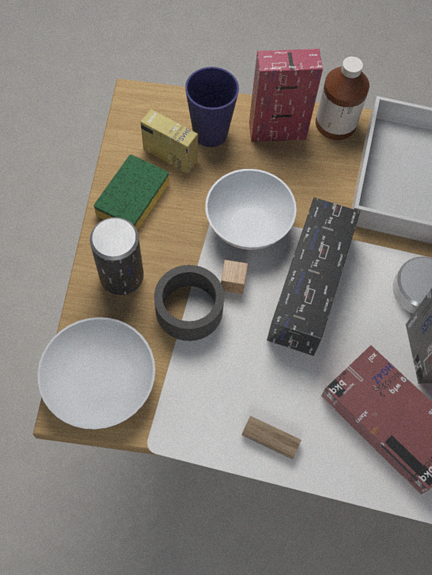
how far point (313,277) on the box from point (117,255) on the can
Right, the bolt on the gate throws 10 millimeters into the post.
roughly 274 millimeters
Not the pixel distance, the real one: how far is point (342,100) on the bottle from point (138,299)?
roughly 436 millimeters
